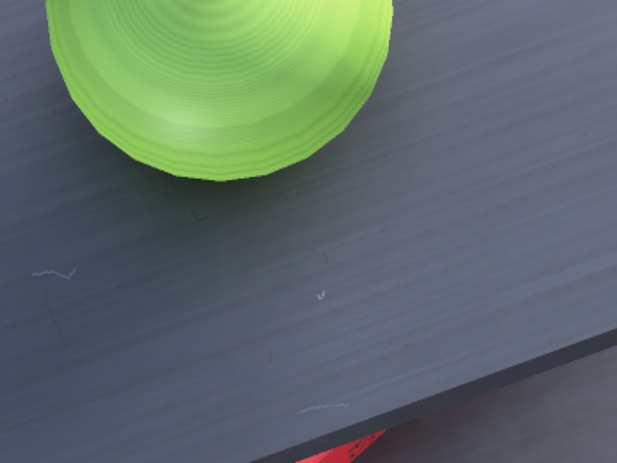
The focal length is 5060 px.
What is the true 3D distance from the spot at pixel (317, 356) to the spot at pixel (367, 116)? Around 45 millimeters
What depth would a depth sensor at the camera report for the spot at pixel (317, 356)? Around 901 millimeters
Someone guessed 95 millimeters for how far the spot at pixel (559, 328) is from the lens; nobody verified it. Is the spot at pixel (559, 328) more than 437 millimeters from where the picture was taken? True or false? True
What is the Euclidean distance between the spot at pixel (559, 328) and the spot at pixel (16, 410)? Around 98 millimeters
